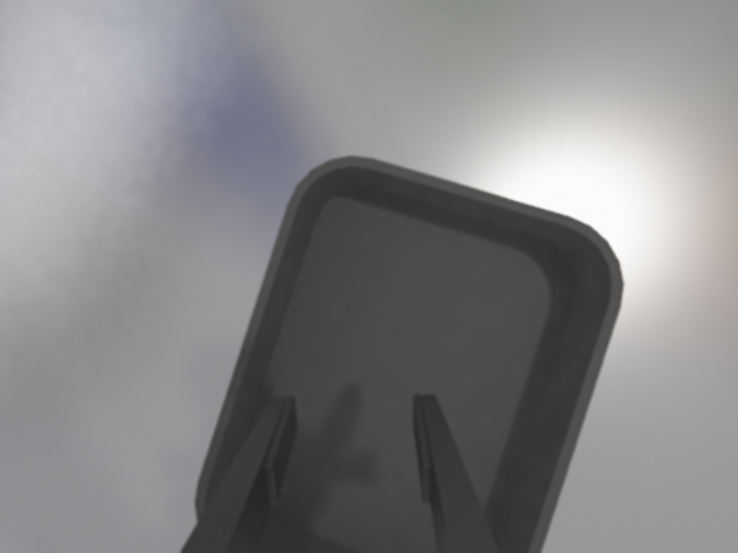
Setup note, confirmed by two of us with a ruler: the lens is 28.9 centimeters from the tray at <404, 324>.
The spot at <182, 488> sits 30.6 centimeters from the camera.
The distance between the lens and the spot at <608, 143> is 28.2 centimeters.
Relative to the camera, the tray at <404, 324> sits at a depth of 28.9 centimeters.
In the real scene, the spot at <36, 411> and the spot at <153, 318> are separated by 12.1 centimeters, point to point.
